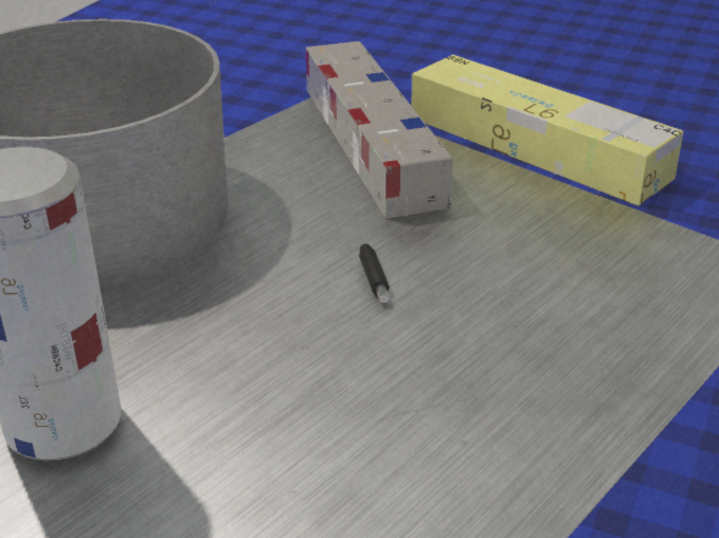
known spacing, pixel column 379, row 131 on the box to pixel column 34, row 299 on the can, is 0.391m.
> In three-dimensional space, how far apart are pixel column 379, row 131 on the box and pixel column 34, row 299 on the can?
0.391m
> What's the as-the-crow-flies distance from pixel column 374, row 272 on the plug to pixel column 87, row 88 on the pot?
0.329m
